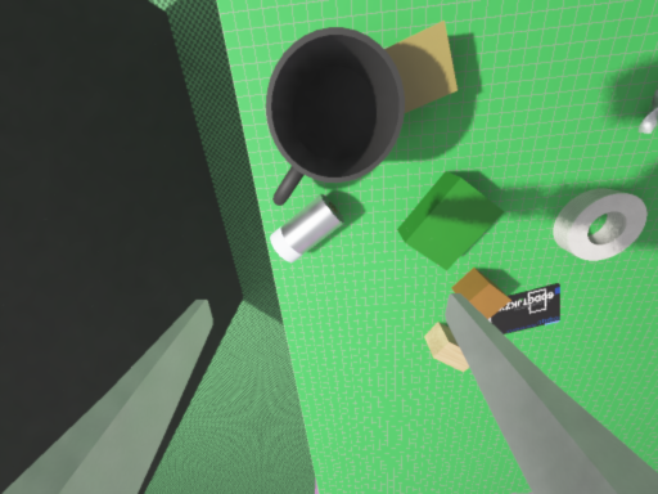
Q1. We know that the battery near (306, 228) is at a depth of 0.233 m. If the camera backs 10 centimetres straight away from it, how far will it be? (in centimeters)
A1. 33.3

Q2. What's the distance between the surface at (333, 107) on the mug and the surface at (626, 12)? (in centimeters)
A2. 21.8

